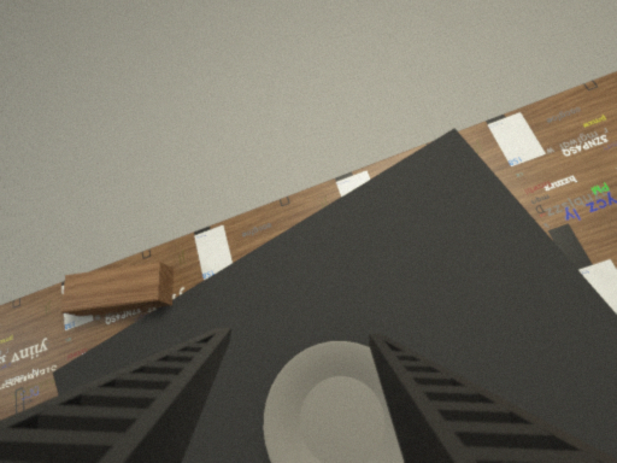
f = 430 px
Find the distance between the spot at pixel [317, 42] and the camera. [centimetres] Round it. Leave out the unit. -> 145
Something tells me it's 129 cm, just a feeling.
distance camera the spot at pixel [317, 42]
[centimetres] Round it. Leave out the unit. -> 145
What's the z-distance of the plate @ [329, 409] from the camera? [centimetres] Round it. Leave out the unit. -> 41
